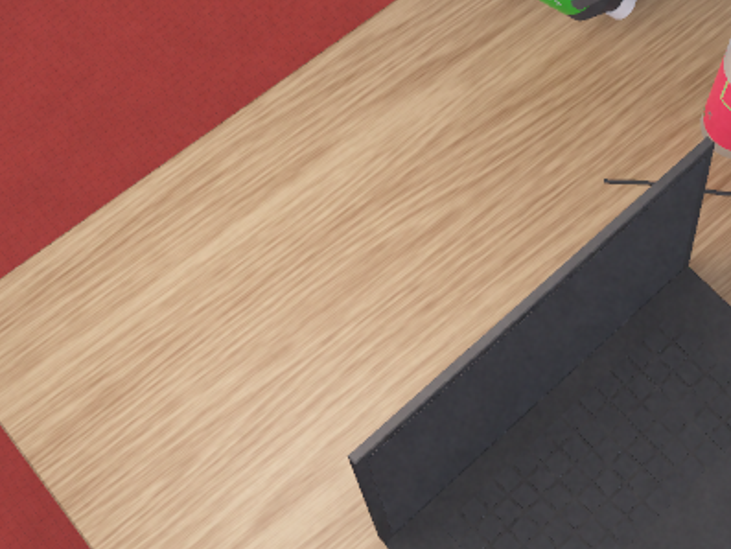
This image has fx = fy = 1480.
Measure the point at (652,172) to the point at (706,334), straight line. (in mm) About 158 millimetres.
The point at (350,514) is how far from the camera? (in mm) About 1198 millimetres.
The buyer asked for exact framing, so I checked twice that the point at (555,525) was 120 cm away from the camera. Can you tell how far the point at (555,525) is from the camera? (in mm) 1200 millimetres.
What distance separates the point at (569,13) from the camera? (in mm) About 1300 millimetres.
